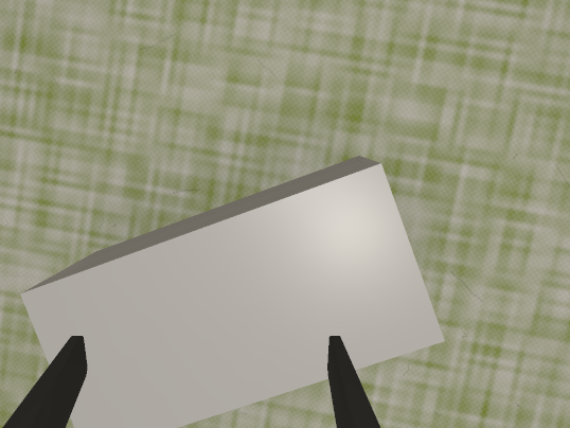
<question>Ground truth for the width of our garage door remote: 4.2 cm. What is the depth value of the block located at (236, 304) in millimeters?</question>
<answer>135</answer>
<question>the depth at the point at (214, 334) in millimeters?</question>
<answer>136</answer>
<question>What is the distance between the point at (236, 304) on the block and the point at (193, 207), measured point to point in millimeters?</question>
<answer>57</answer>
